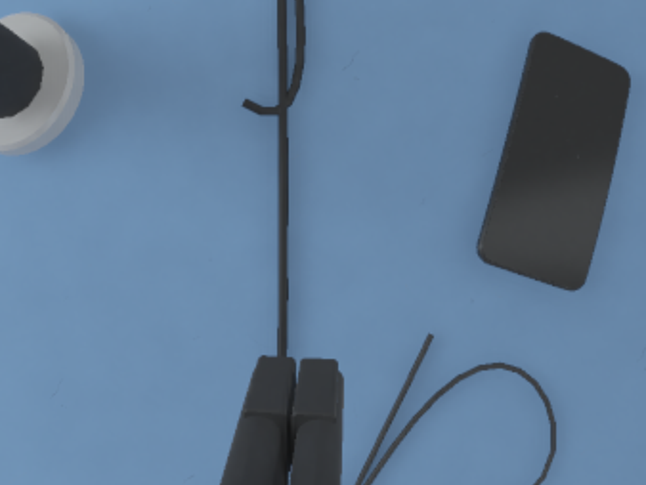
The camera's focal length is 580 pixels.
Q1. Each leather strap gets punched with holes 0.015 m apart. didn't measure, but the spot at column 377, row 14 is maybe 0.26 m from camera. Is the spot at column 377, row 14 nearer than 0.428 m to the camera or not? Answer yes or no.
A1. Yes

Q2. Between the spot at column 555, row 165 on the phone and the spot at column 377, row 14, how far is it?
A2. 0.144 m

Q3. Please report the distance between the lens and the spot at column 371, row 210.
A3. 0.337 m

